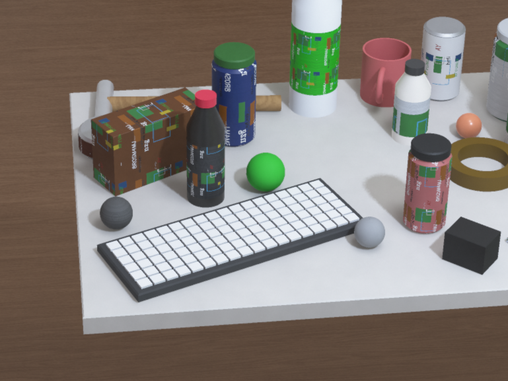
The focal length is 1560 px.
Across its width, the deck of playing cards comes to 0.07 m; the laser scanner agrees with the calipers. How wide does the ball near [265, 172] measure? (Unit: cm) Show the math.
Depth ≈ 224.4 cm
Edge pixels: (246, 172), (285, 172)
Span in pixels = 285 - 246 = 39 px
Physical span = depth × span in pixels / focal length = 224.4 × 39 / 1560 = 5.6 cm
